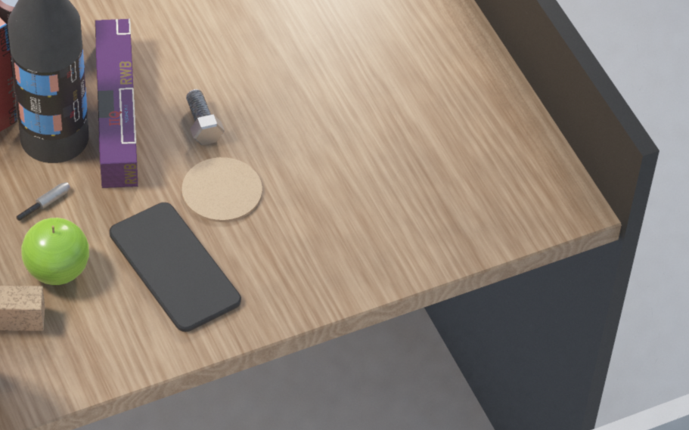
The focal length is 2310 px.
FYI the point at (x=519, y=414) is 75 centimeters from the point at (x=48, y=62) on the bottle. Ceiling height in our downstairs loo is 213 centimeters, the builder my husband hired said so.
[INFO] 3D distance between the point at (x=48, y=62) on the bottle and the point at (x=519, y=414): 75 centimeters.
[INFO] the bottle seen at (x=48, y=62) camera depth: 197 centimeters.
